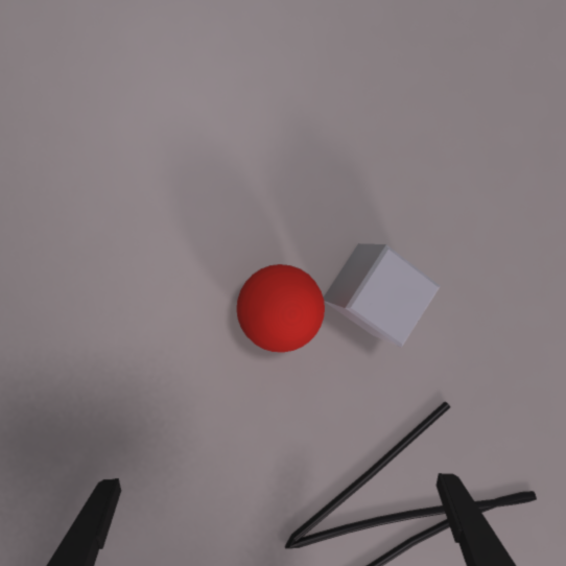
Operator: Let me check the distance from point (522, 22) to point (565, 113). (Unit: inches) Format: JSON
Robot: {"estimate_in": 1.9}
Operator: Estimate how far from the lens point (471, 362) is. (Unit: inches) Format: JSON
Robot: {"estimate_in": 10.1}
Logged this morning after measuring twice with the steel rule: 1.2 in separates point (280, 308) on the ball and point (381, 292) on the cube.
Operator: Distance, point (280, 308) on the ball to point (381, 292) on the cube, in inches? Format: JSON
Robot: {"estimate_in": 1.2}
